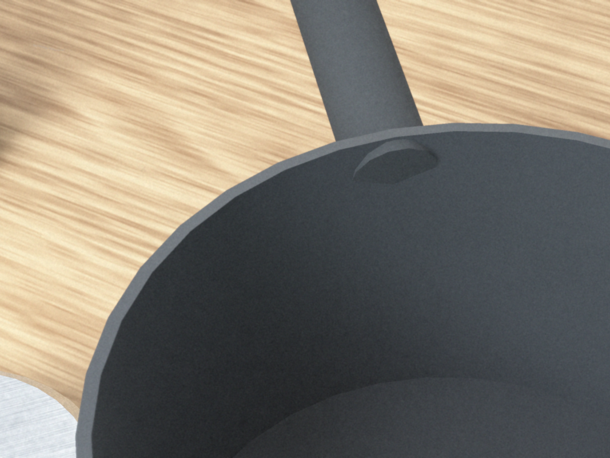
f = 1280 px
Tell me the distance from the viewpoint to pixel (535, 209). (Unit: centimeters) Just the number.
31.9
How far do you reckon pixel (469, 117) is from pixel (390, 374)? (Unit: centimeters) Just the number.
12.5
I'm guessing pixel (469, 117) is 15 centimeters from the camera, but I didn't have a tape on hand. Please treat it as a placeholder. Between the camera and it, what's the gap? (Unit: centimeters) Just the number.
45.3
